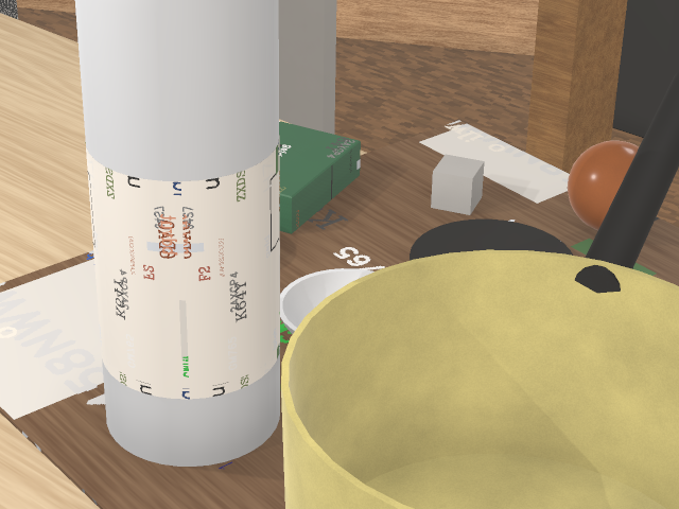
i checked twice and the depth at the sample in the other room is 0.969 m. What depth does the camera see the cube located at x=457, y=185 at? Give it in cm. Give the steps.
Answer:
Real size ≈ 3.2 cm
Edge pixels: (432, 180), (481, 189)
Apparent size = √((481 - 432)² + (189 - 180)²) = 50 px
Focal length ≈ 1520 px
Depth = focal length · real size / apparent size = 1520 · 3.2 / 50 = 97.3 cm
